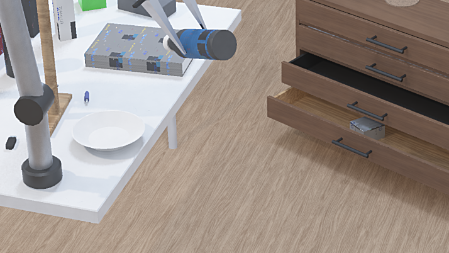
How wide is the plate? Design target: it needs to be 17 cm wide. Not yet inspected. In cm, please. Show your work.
Distance from the camera ≈ 257.5 cm
Edge pixels: (72, 130), (144, 130)
Size in pixels = 144 − 72 = 72 px
Focal length ≈ 1310 px
Real size = distance from the camera × size in pixels / focal length = 257.5 × 72 / 1310 = 14.2 cm
